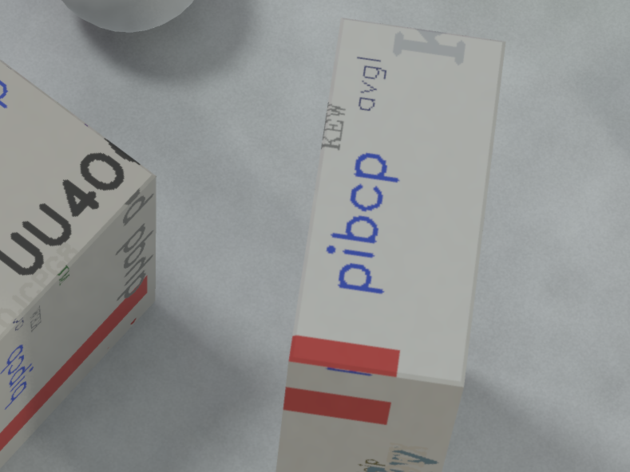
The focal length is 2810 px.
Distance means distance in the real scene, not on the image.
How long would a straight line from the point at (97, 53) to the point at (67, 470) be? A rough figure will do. It comes to 13 centimeters.
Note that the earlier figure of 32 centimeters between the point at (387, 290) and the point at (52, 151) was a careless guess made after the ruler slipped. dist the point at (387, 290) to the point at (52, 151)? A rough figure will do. My estimate is 15 centimeters.
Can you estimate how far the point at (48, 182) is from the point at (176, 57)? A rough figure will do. Around 12 centimeters.
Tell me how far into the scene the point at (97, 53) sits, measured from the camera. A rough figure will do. 81 centimeters from the camera.
